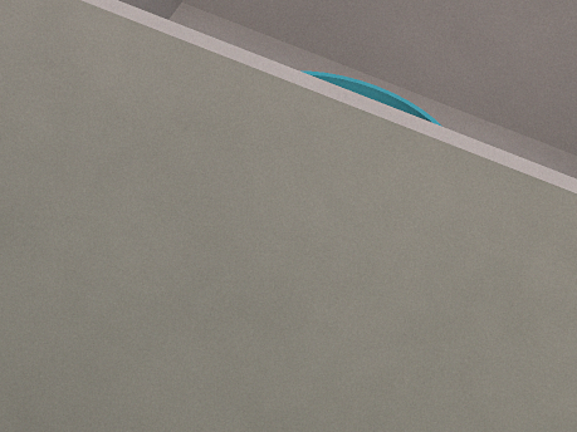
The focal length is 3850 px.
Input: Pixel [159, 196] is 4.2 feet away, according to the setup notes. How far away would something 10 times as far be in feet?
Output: 42
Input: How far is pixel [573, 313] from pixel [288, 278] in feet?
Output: 0.3
